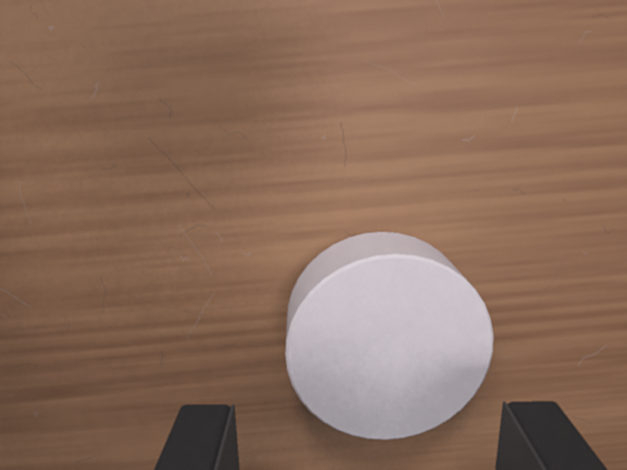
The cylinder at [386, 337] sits 12.9 cm from the camera.
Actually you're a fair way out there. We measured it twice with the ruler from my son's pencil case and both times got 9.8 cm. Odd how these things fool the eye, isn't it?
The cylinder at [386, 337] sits 9.8 cm from the camera.
